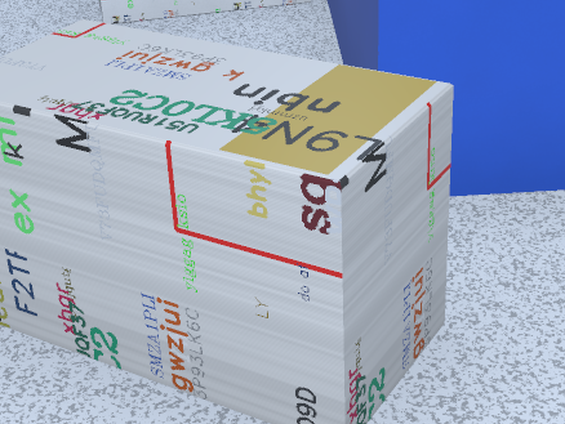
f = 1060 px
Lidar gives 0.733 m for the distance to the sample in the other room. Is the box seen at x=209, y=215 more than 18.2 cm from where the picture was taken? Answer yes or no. yes
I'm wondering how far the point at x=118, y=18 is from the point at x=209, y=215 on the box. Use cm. Straight line: 32.8 cm.
